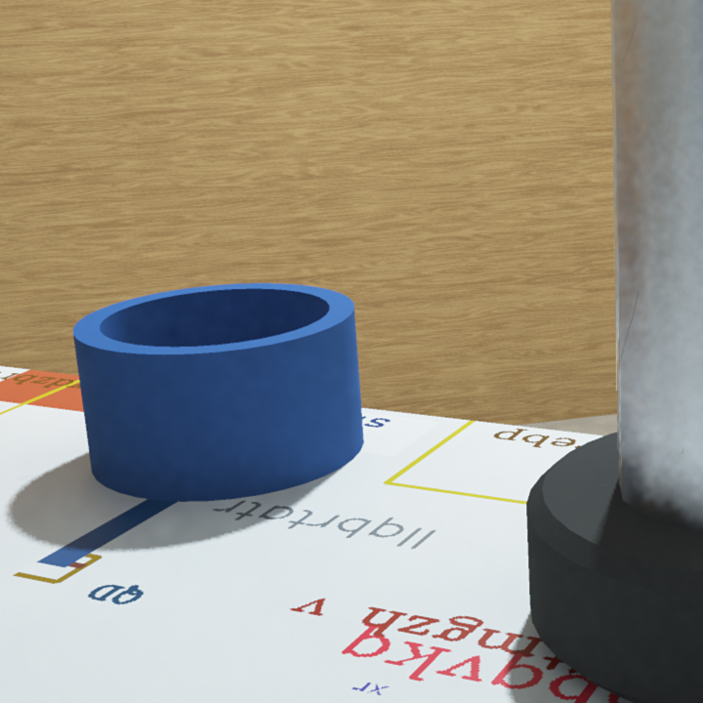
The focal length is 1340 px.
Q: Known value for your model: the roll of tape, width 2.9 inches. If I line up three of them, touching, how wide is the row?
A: 8.7 inches
